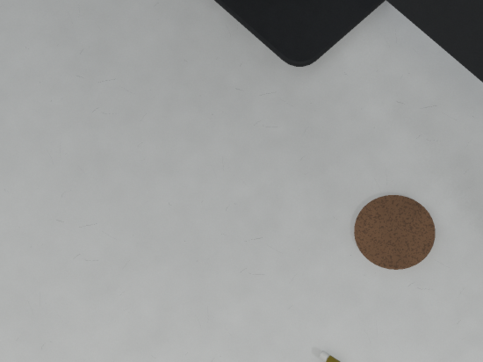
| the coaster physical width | 9 centimetres |
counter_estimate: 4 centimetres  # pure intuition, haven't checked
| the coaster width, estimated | 9 centimetres |
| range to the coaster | 261 centimetres |
